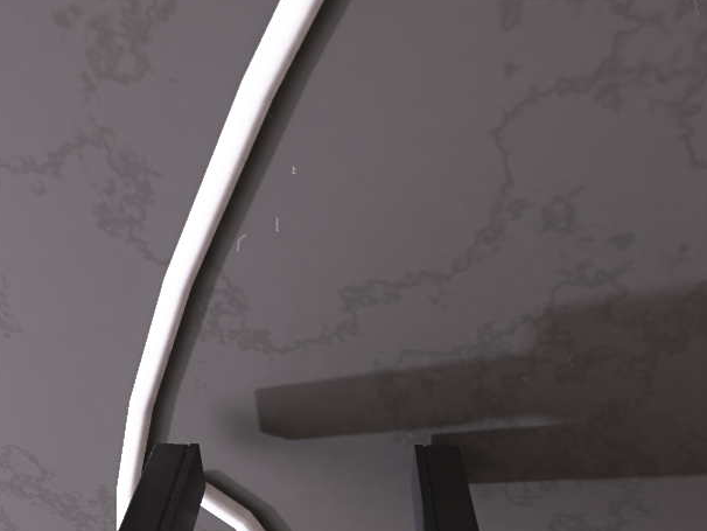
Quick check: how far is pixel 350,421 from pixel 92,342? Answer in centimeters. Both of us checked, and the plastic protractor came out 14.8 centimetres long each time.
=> 6.9
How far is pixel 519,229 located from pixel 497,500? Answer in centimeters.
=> 7.4
